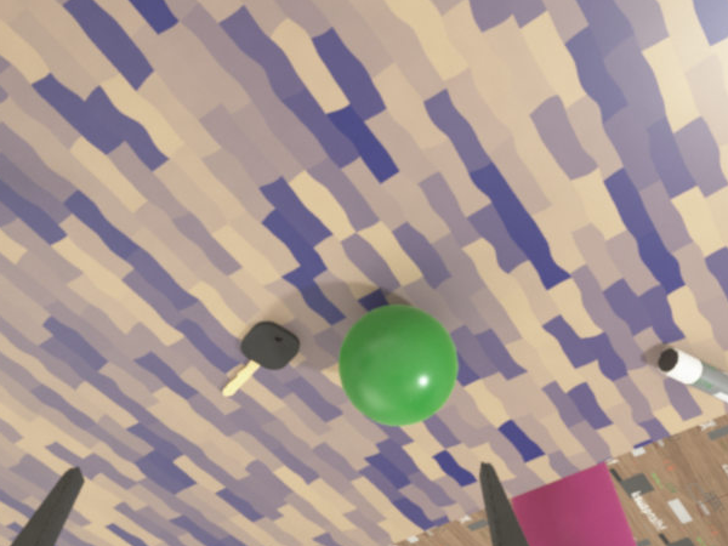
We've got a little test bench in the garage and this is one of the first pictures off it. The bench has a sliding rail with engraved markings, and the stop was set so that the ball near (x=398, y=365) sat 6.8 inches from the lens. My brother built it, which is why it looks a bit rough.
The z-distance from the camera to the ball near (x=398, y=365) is 6.8 inches.
